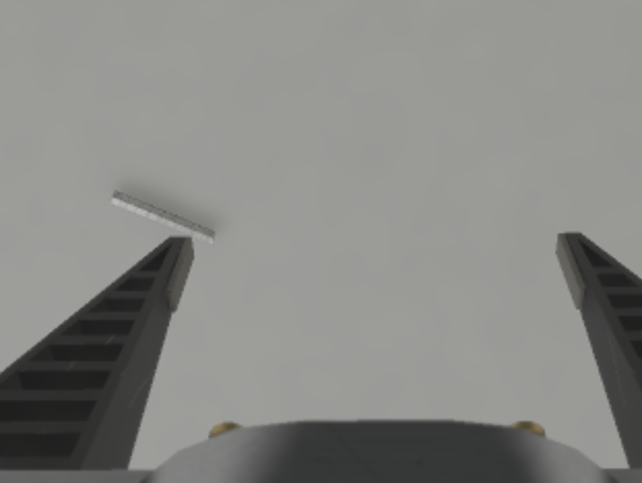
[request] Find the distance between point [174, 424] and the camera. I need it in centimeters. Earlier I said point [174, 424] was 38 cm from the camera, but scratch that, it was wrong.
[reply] 33.6 cm
